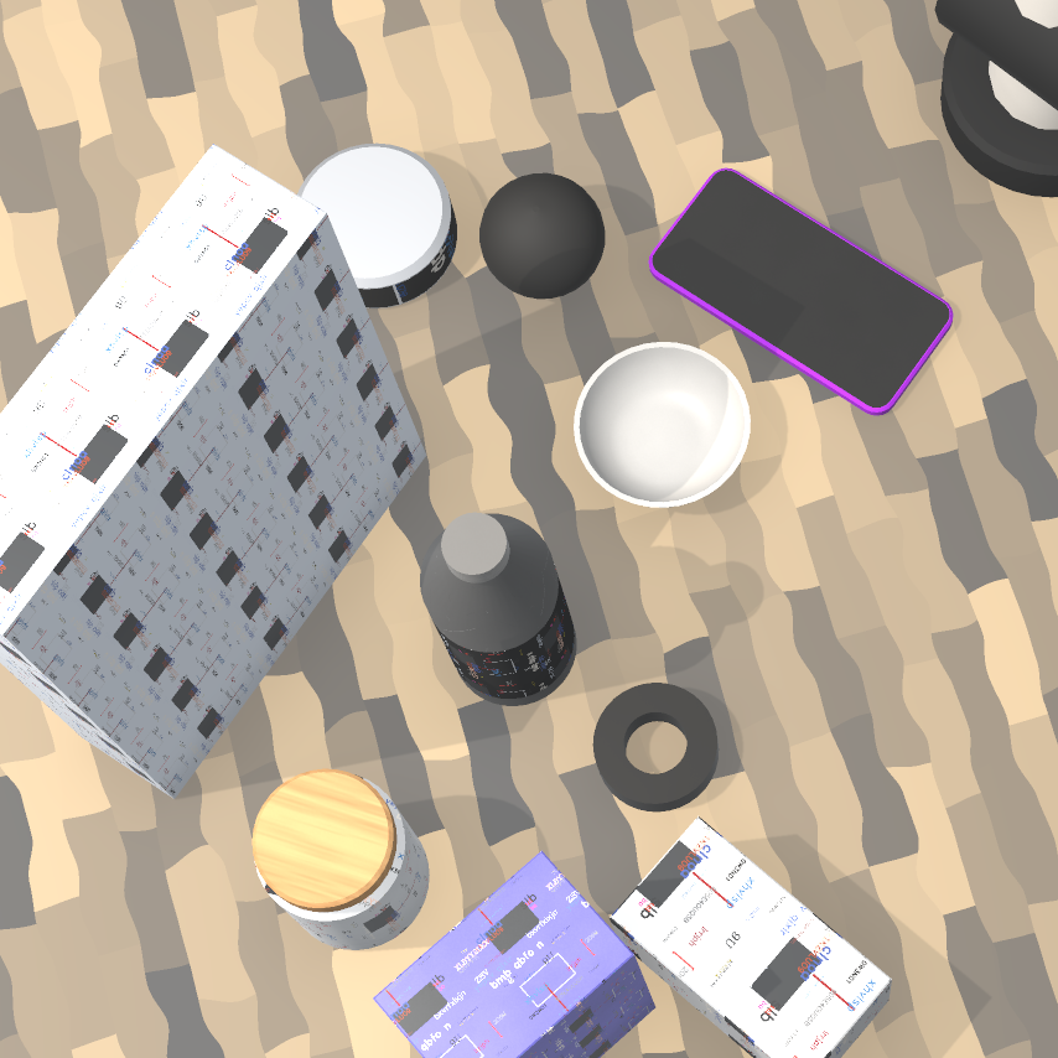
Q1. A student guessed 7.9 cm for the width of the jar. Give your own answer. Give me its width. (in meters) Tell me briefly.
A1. Just about 0.069 metres.

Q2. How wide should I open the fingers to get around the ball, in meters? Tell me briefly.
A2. 0.065 metres wide.

